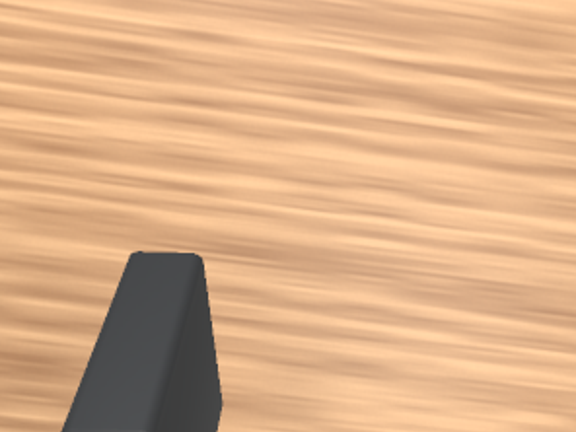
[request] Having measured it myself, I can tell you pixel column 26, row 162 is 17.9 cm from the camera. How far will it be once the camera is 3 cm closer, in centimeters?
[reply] 14.9 cm
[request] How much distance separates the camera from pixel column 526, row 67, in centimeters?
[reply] 17.3 cm
